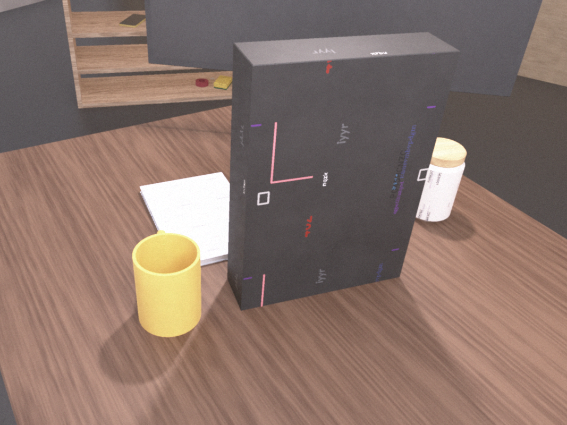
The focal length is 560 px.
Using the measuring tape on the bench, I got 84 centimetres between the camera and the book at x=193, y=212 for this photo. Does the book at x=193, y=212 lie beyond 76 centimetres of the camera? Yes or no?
Yes
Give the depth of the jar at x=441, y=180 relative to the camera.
83.3 centimetres
